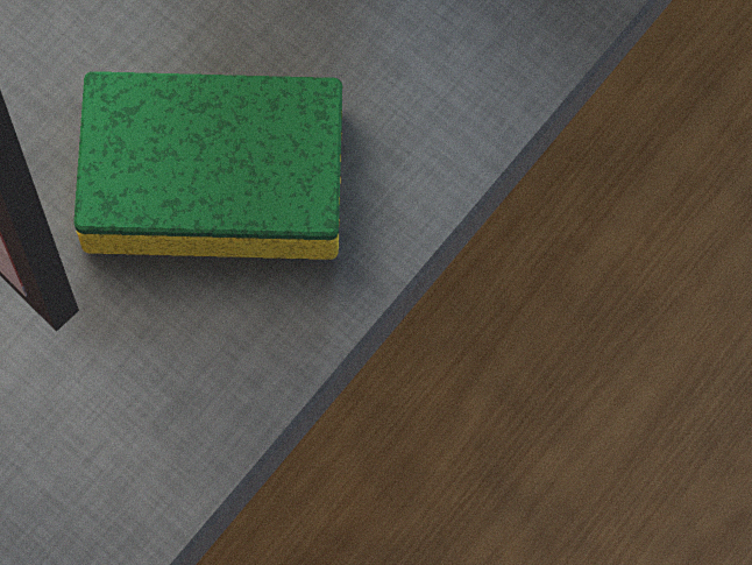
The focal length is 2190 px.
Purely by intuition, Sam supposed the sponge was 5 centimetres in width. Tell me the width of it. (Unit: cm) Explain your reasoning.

Depth ≈ 71.7 cm
Edges: (205, 255), (210, 74)
Size in pixels = √((210 - 205)² + (255 - 74)²) = 181 px
Real size = depth × size in pixels / focal length = 71.7 × 181 / 2190 = 5.9 cm
